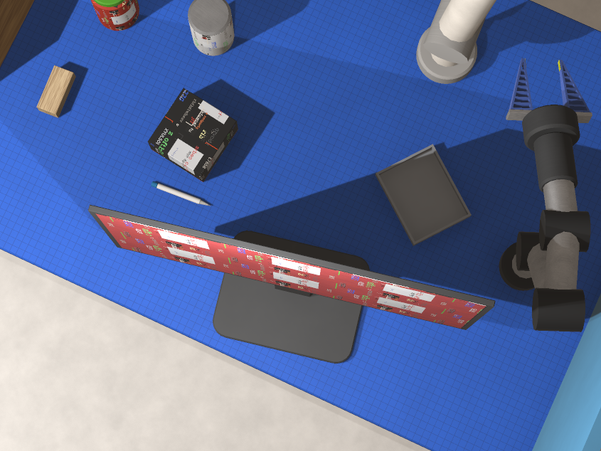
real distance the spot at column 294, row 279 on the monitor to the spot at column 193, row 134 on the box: 0.36 meters
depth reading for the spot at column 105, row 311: 3.09 meters
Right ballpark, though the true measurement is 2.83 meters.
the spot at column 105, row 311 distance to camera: 2.83 meters
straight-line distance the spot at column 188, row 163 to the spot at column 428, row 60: 0.37 meters
